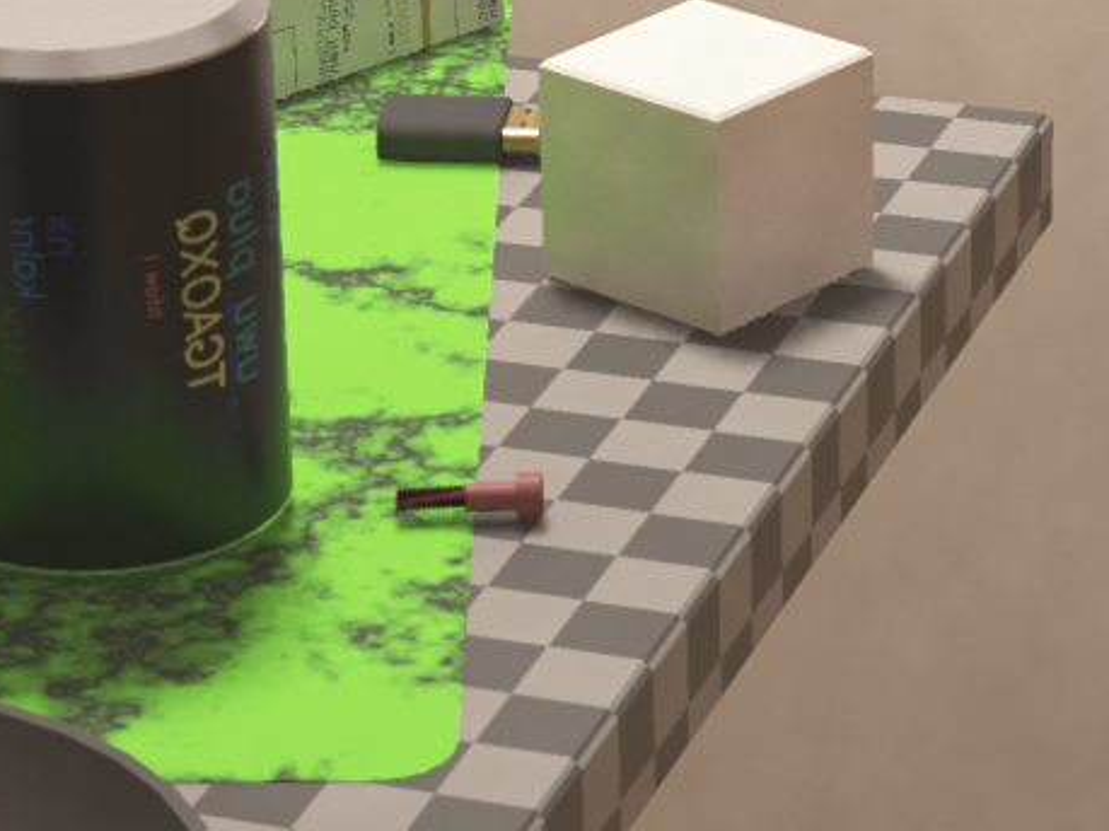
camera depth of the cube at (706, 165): 1116 mm.
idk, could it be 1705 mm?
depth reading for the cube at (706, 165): 1116 mm.
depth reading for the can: 1000 mm.
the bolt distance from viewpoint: 1049 mm.
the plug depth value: 1217 mm.
